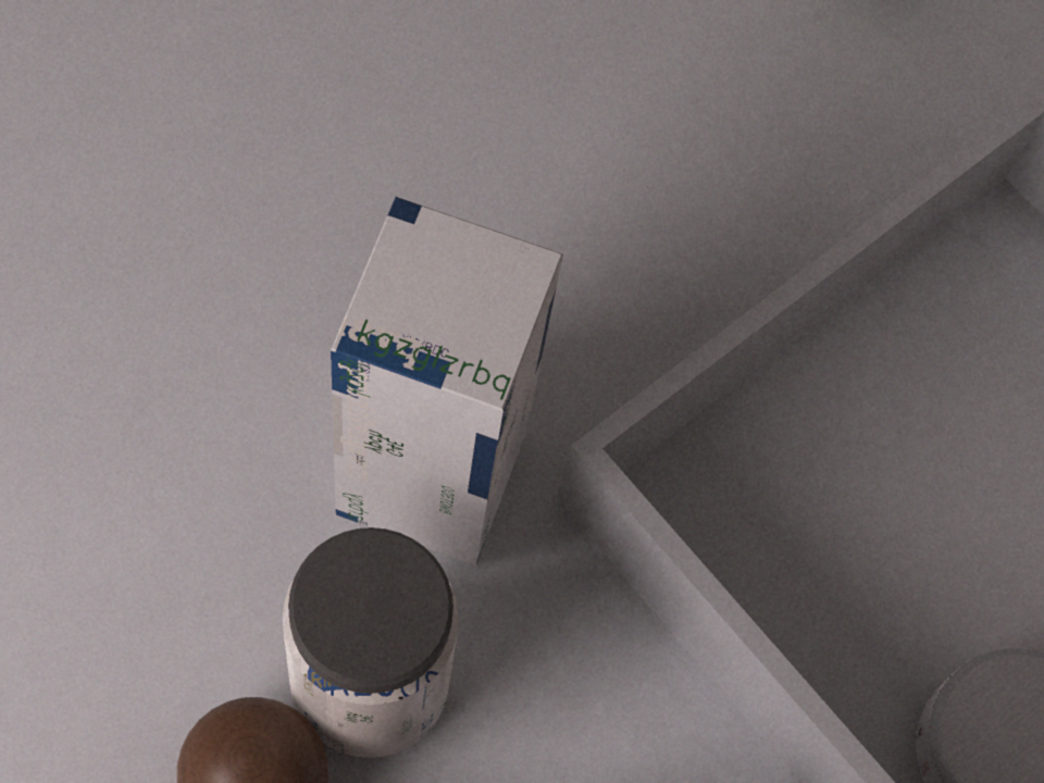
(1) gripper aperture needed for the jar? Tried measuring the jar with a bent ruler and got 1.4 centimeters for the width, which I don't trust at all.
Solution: 7 centimeters
